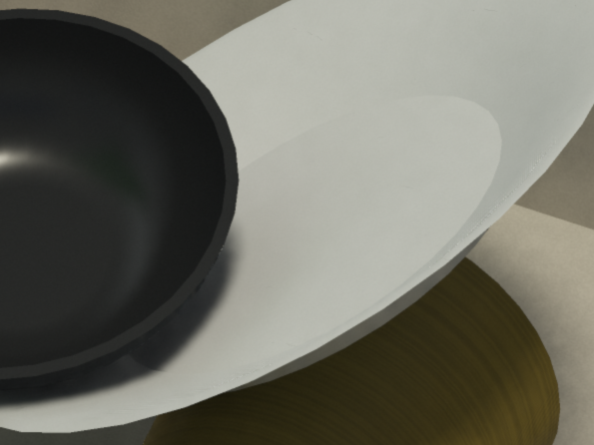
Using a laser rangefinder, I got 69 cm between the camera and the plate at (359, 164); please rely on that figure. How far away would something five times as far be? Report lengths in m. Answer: 3.45 metres.
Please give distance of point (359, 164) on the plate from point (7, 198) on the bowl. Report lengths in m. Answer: Approx. 0.082 metres.
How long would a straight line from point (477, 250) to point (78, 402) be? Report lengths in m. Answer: Approx. 0.193 metres.
